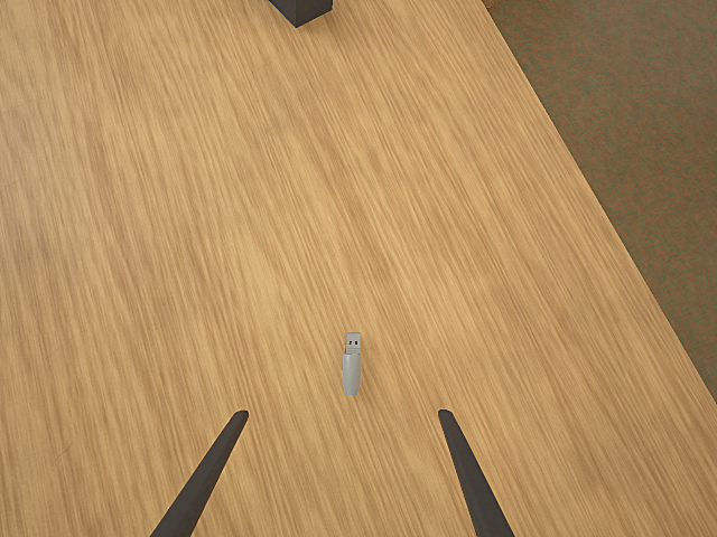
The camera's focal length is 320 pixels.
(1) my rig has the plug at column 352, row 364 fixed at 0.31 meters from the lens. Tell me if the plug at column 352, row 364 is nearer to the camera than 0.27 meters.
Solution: No.
